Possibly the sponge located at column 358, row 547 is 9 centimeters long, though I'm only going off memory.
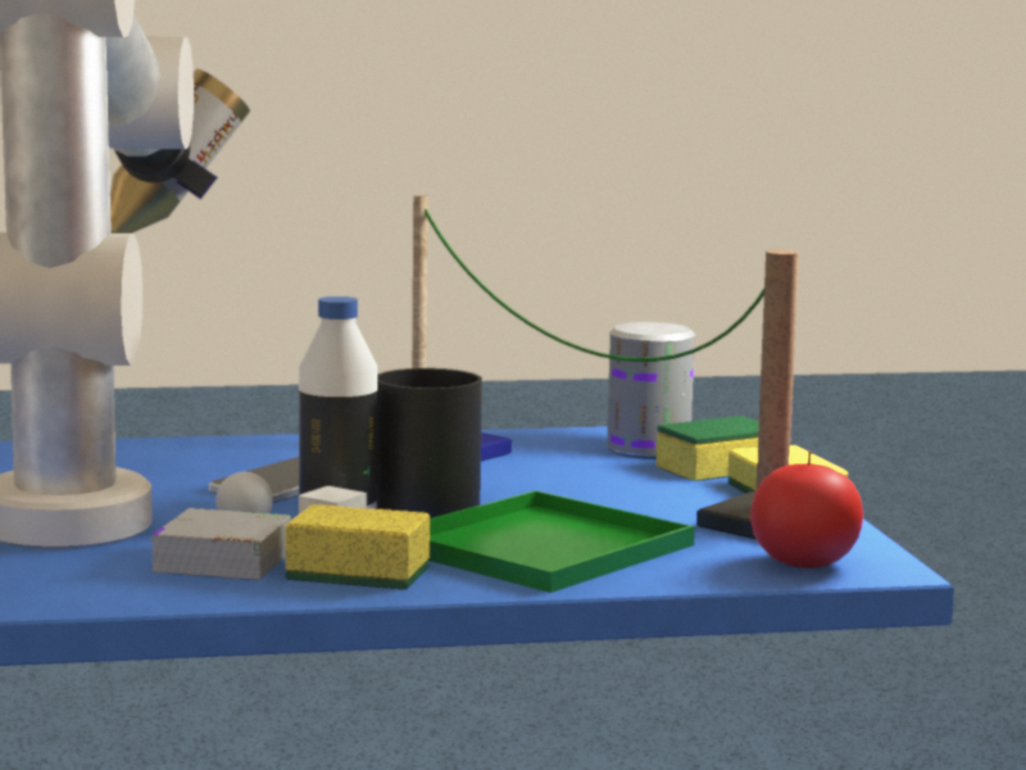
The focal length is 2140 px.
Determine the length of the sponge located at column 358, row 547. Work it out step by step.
Distance: about 149.3 cm
Endpoints: (286, 541), (428, 552)
Apparent size = sqrt((428 - 286)^2 + (552 - 541)^2) = 142 px
Actual size = distance * apparent size / focal length = 149.3 * 142 / 2140 = 9.9 cm
